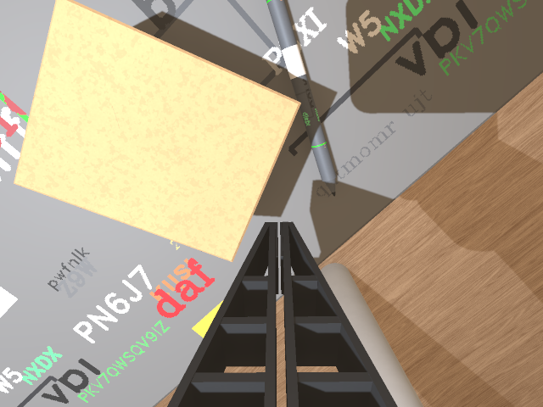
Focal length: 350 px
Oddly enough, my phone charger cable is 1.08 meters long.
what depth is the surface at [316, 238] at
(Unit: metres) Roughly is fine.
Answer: 0.19 meters
